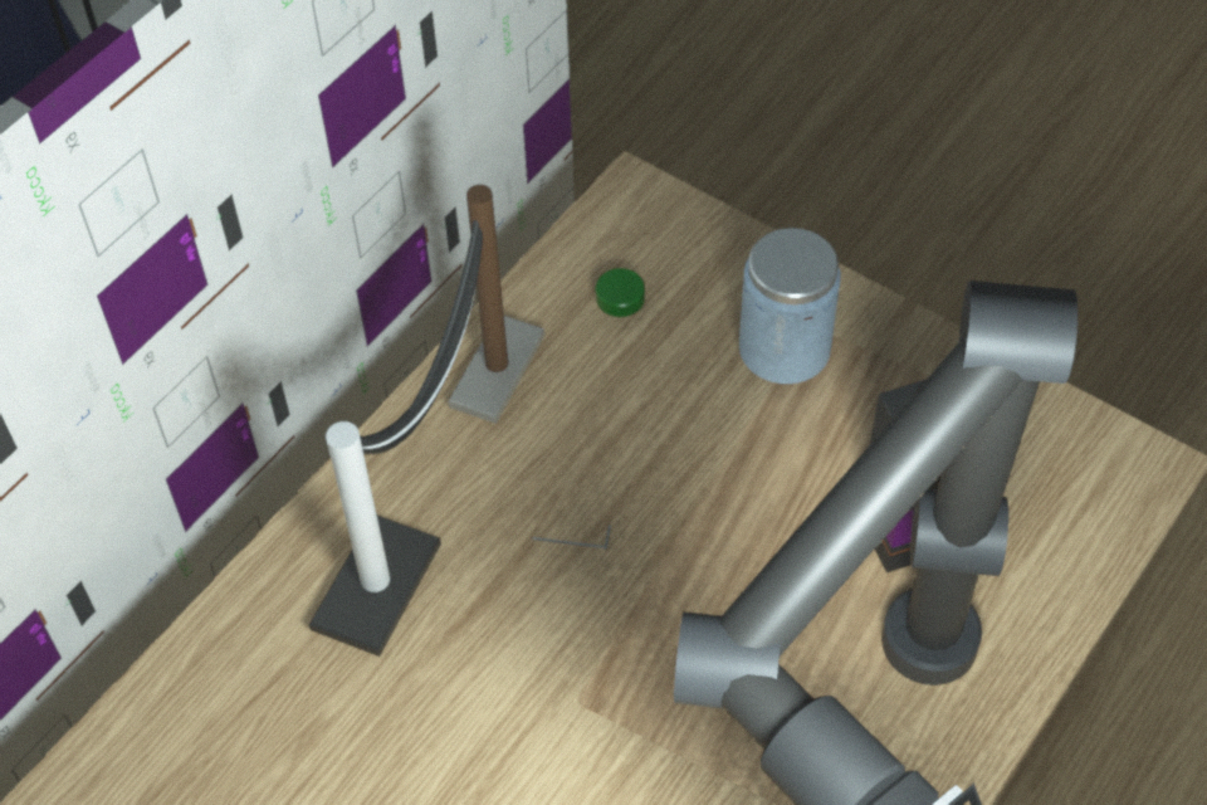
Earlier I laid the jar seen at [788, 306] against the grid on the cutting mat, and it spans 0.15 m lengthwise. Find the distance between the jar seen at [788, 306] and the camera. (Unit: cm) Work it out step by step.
Physical span = 15.0 cm (from the question)
Opposite edges: (780, 383), (797, 229)
Apparent span = sqrt((797 - 780)^2 + (383 - 229)^2) = 155 px
Focal length: about 1900 px
Distance from the camera = focal length * physical span / apparent span = 1900 * 15.0 / 155 = 183.9 cm
